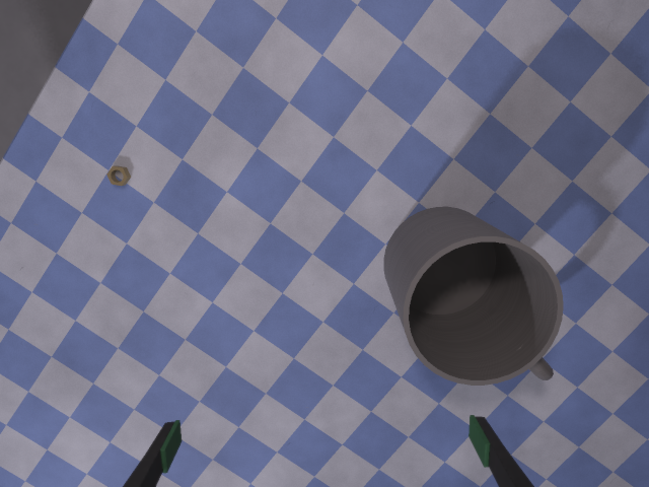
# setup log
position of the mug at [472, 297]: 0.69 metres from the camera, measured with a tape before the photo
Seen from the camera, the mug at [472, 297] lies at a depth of 0.69 metres.
